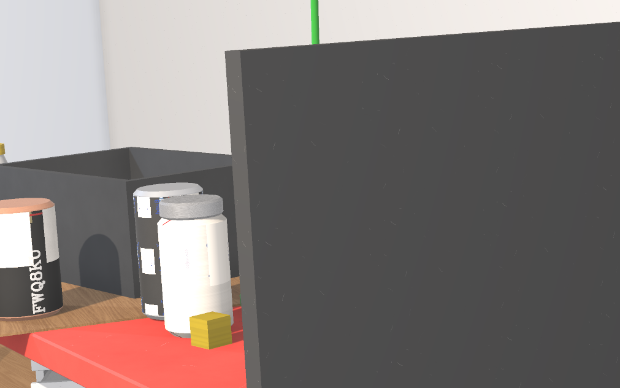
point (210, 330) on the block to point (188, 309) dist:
44 mm
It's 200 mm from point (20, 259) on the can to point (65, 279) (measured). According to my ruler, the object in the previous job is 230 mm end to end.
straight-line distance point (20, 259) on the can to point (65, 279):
200 mm
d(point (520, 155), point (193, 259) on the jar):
365 mm
